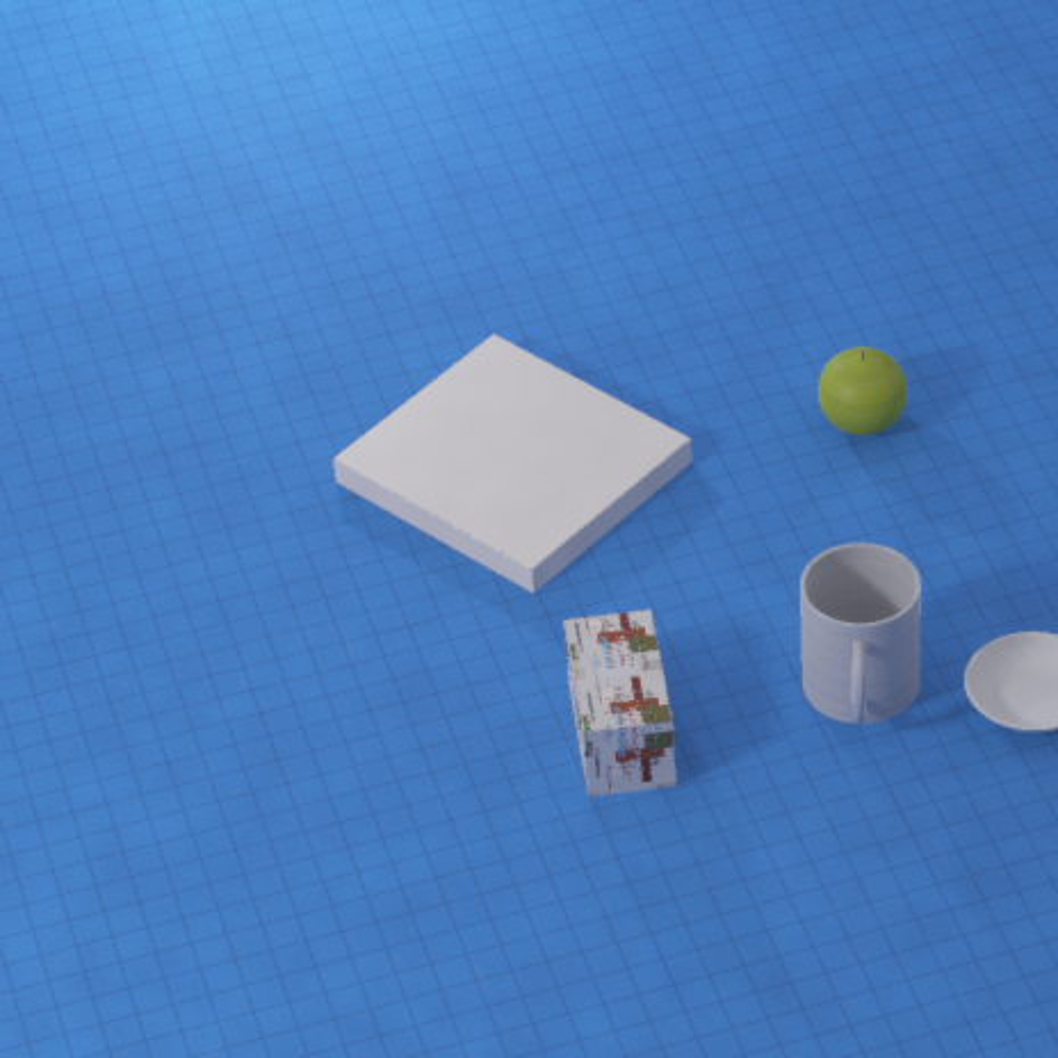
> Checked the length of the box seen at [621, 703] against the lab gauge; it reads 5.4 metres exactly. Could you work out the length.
That 5.4 metres doesn't fit this picture. I'd estimate 0.14 metres.
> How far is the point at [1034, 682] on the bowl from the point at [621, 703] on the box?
My estimate is 0.33 metres.
